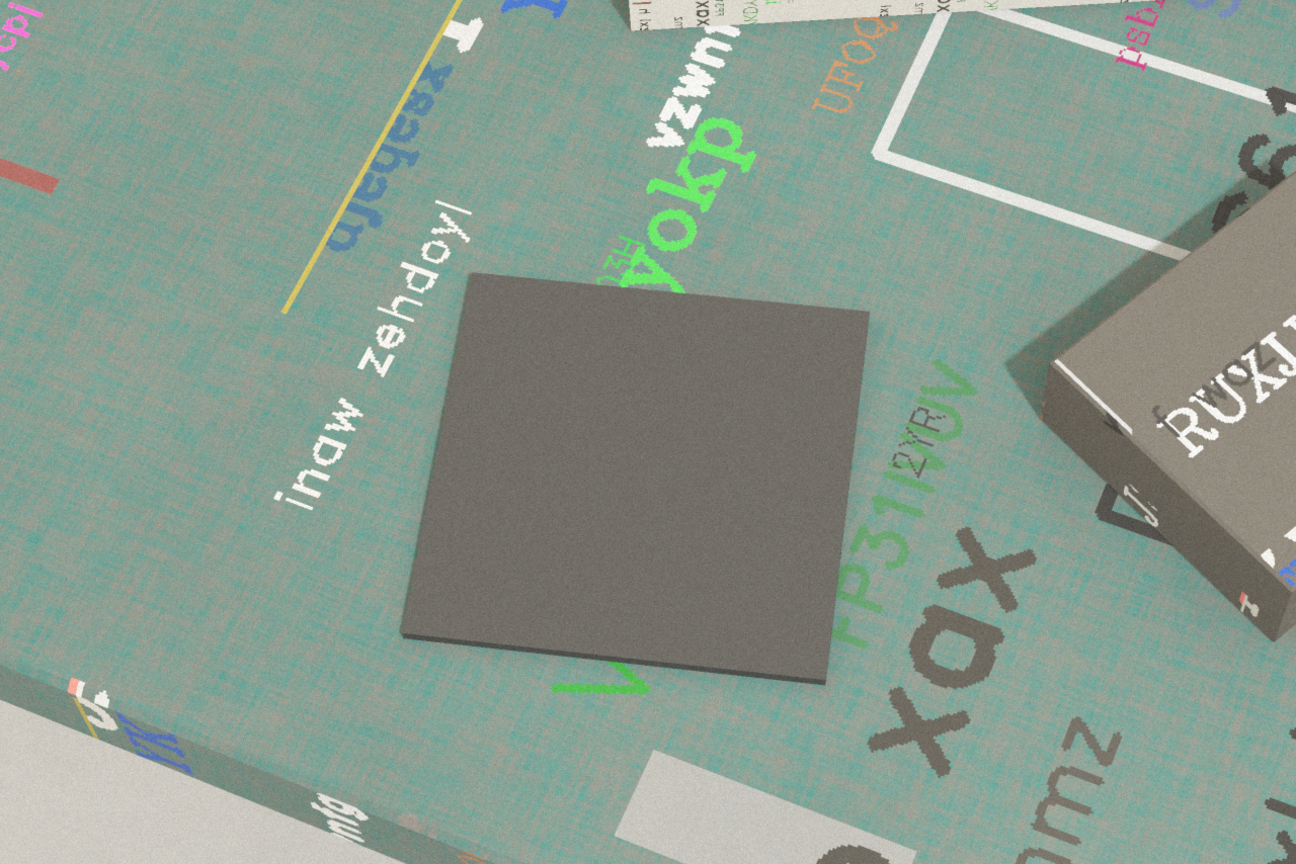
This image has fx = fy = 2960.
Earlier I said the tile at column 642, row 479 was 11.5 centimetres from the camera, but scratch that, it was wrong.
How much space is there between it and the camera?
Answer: 68 centimetres
